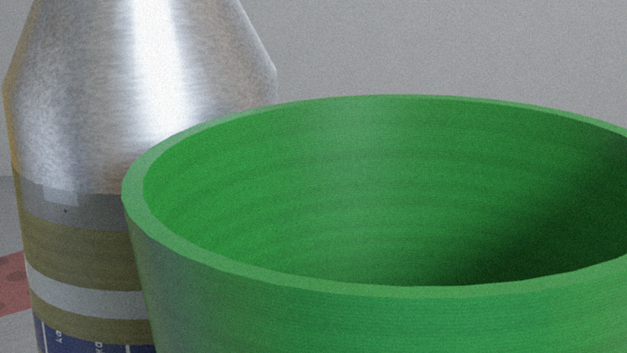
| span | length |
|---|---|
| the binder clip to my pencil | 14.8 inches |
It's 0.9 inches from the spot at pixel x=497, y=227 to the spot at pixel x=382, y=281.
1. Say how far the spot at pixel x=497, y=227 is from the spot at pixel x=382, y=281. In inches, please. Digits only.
0.9
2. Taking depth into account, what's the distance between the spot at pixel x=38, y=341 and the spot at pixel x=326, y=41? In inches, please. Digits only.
78.4
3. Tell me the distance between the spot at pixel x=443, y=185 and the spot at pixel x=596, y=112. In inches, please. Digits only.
83.3
